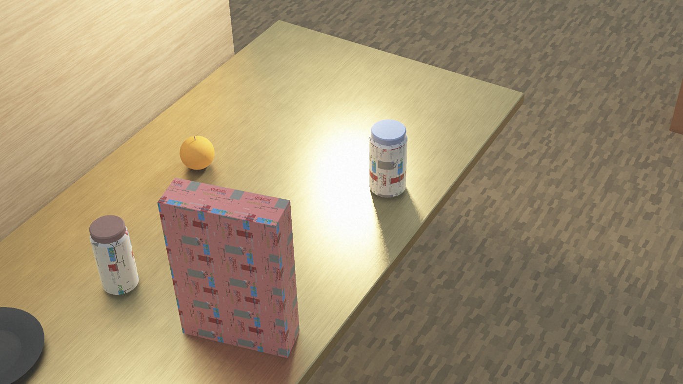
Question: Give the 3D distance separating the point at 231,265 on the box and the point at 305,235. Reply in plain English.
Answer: That's roughly 1.1 feet.

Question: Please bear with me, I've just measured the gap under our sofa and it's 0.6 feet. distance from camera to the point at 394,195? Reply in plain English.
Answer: Around 6 feet.

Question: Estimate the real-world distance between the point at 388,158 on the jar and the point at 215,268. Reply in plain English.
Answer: ~1.5 feet

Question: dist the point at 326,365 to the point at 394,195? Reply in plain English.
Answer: Roughly 3.1 feet in a straight line.

